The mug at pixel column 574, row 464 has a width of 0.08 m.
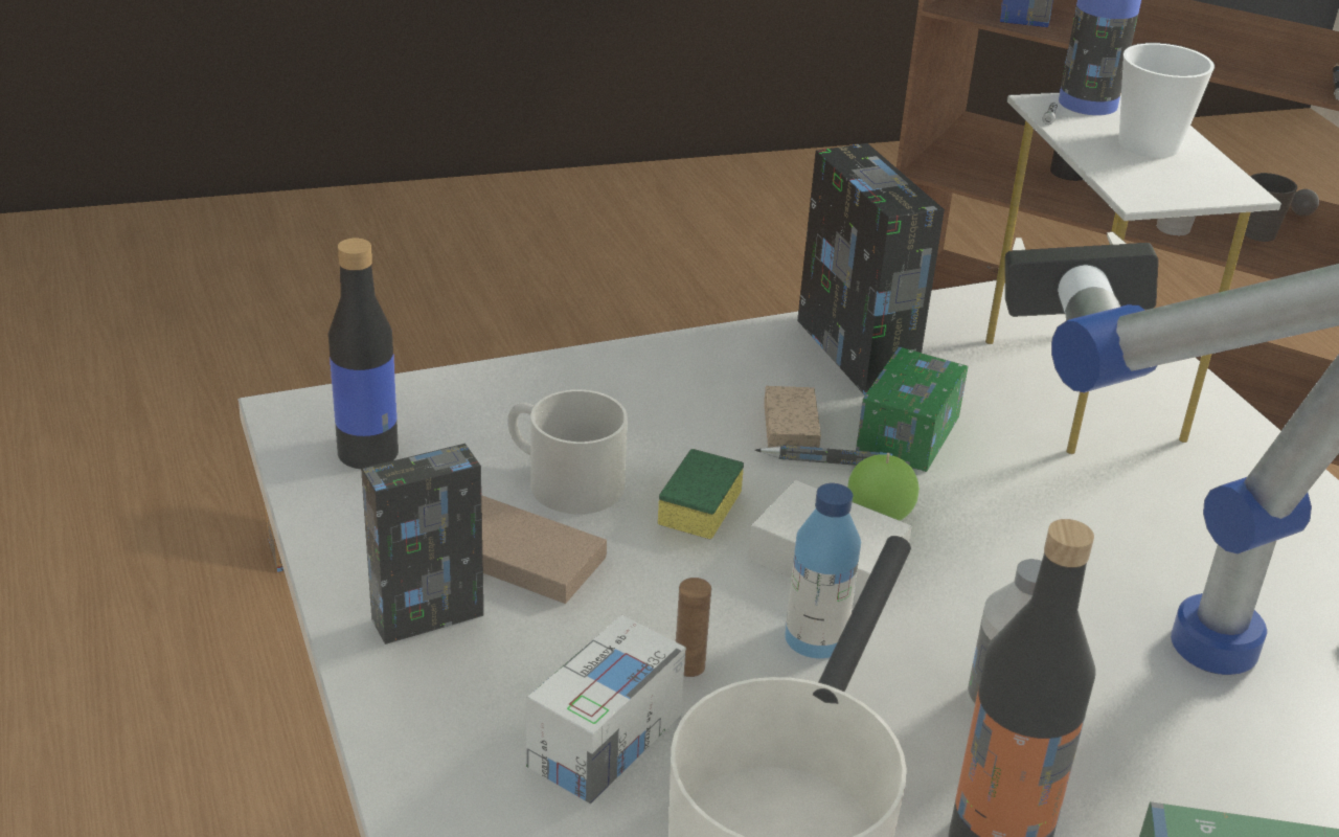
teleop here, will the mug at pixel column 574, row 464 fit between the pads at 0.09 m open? yes
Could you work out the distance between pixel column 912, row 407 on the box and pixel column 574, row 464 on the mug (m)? Straight line: 0.28 m.
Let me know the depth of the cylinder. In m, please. That's 1.1 m.
